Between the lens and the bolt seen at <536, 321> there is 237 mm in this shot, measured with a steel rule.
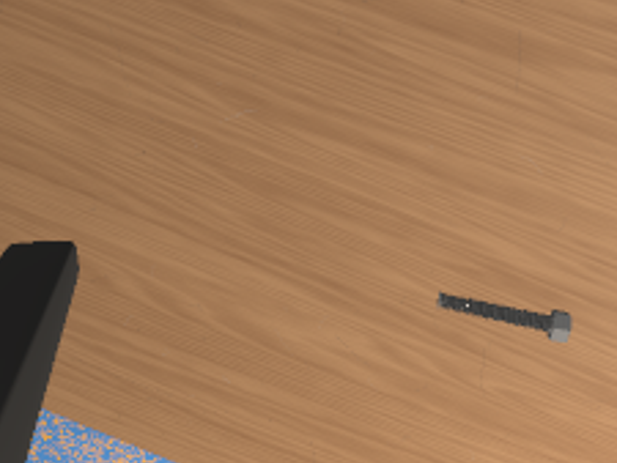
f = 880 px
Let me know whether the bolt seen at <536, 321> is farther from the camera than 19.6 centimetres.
yes

